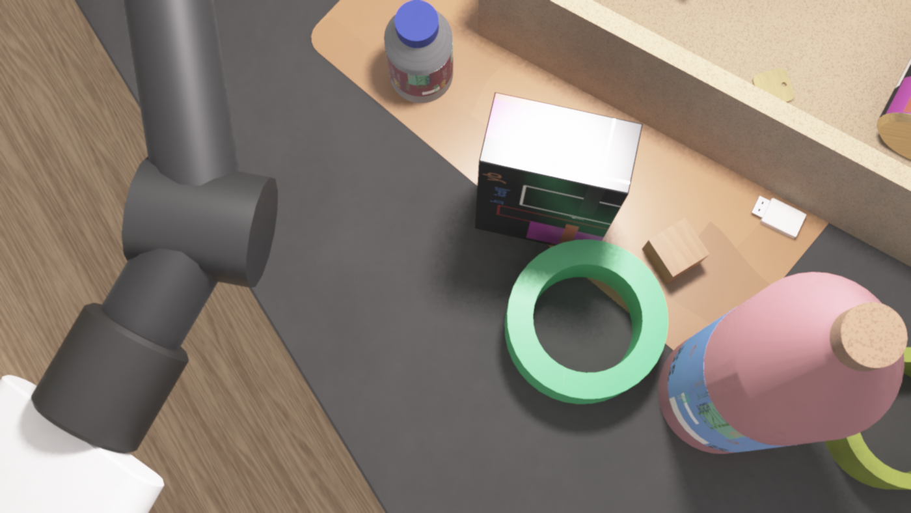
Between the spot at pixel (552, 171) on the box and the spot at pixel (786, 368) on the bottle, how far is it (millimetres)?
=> about 185 mm
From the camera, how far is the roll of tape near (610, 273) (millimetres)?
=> about 791 mm
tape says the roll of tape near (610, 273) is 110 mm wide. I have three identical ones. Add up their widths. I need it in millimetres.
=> 330 mm
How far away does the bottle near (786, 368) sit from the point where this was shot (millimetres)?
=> about 530 mm
